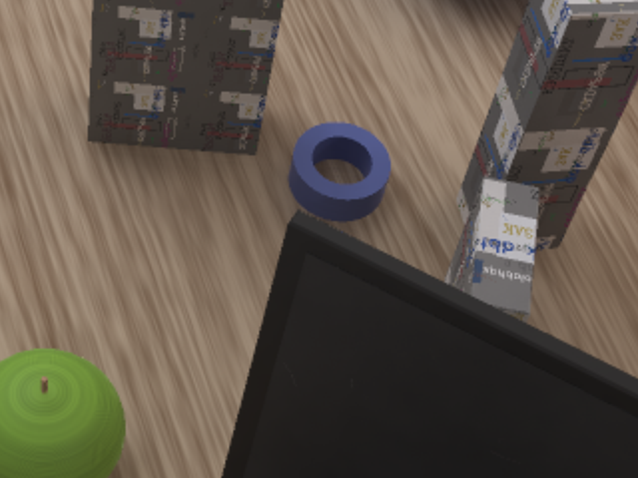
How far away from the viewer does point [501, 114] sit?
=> ~744 mm.
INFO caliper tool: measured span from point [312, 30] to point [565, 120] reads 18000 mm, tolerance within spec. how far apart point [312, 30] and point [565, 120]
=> It looks closer to 209 mm, so I'd double-check that 18000 mm.
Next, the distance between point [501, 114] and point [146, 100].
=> ~180 mm.
